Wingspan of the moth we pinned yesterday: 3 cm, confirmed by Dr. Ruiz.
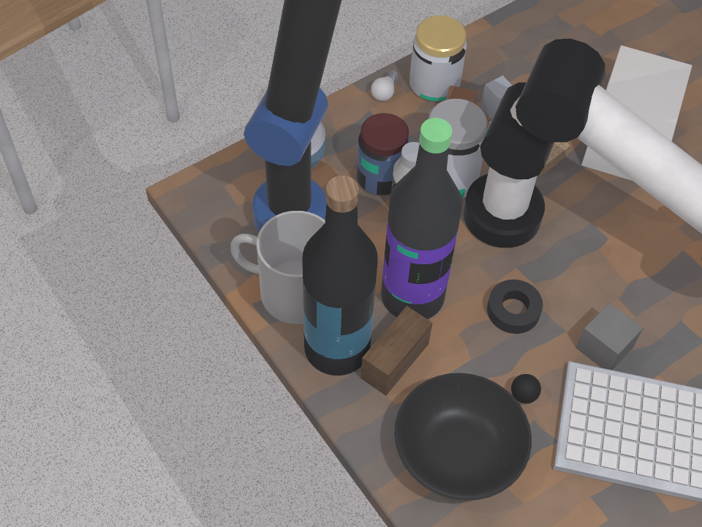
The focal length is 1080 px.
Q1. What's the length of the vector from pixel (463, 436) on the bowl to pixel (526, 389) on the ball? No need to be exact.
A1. Roughly 9 cm.

